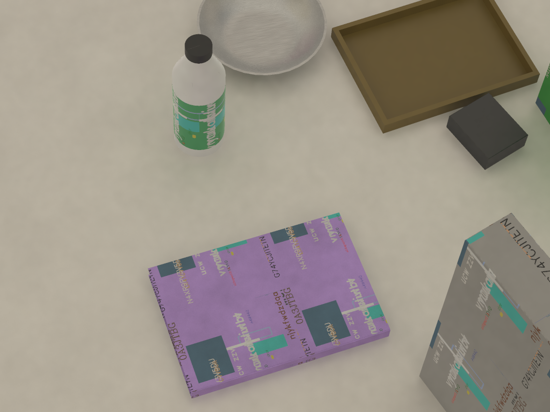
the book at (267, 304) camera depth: 1.51 m.
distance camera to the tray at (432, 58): 1.71 m.
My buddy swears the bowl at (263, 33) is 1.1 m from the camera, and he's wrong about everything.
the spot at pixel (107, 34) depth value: 1.71 m.
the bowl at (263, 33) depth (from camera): 1.72 m.
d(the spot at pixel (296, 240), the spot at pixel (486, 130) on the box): 0.27 m.
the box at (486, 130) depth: 1.63 m.
